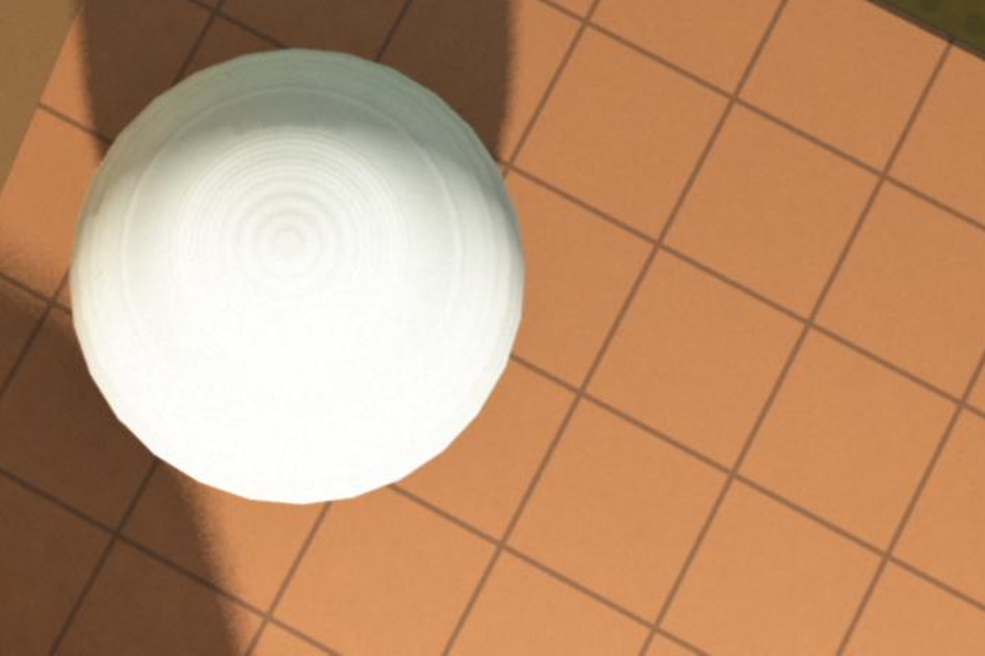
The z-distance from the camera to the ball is 0.27 m.
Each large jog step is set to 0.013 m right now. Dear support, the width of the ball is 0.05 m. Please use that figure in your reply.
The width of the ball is 0.05 m.
